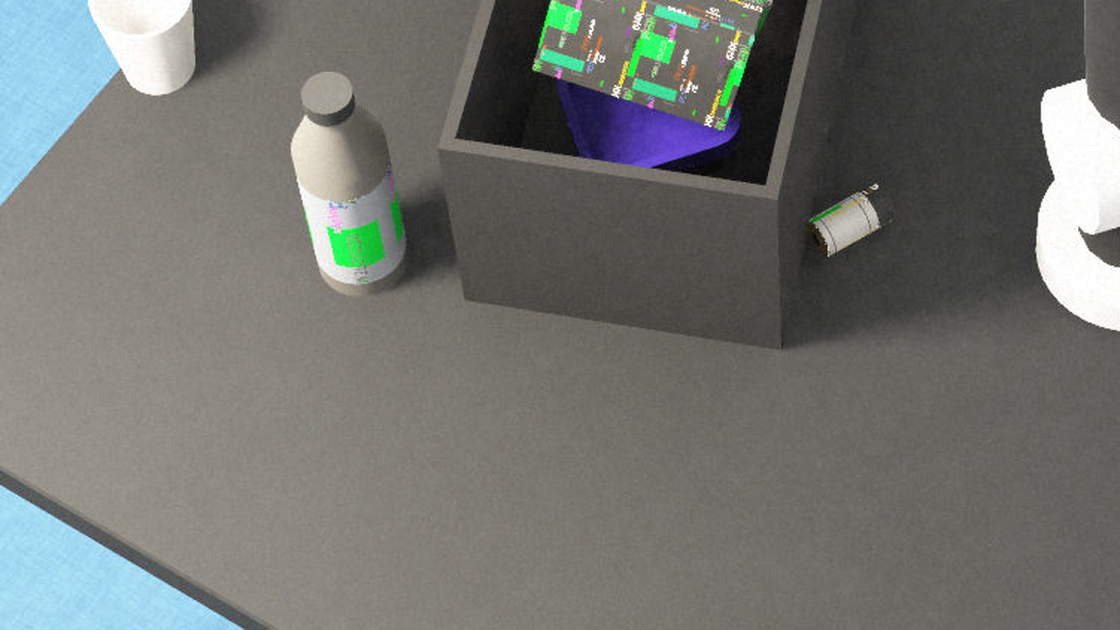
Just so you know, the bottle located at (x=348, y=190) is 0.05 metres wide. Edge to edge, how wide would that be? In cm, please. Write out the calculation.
Physical span = 5.0 cm, as given
Answer: 5.0 cm
